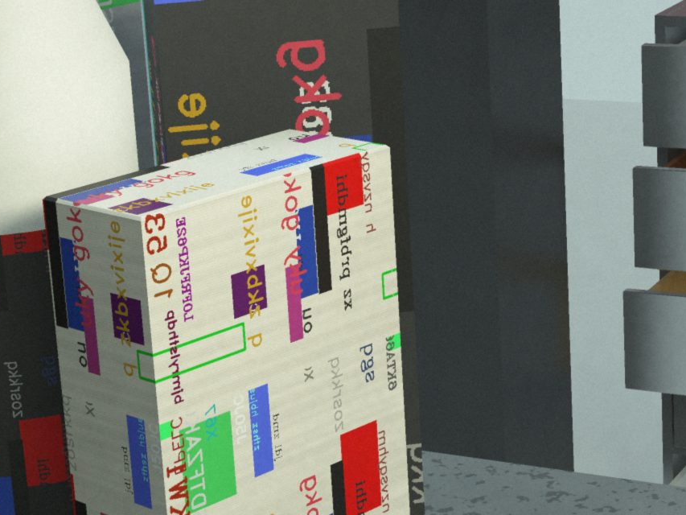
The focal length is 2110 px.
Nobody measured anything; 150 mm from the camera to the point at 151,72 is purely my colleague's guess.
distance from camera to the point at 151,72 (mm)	660
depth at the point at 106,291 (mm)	525
